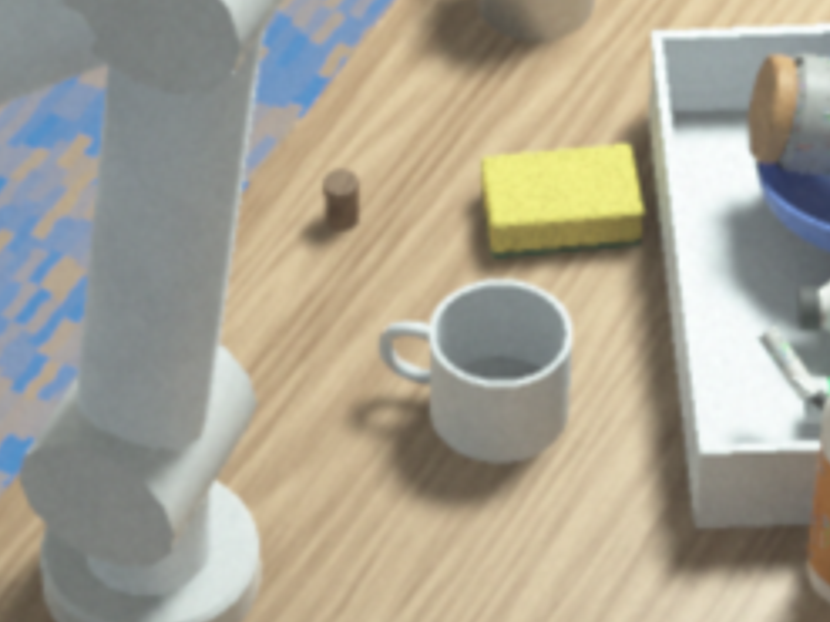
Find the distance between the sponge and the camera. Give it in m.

roughly 2.7 metres

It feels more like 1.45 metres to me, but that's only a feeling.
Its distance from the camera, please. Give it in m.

roughly 2.7 metres

